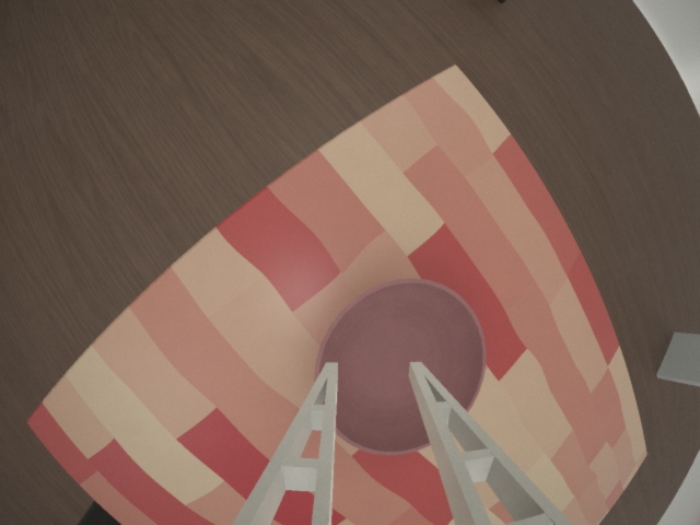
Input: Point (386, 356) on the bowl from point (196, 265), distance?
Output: About 16.1 centimetres
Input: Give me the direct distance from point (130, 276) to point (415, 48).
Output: About 117.7 centimetres
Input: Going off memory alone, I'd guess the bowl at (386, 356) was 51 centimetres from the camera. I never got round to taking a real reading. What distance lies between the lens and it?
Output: About 24.9 centimetres
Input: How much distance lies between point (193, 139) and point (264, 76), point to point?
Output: About 28.9 centimetres
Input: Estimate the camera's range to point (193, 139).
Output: About 80.4 centimetres
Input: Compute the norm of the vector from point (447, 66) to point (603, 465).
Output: About 123.7 centimetres
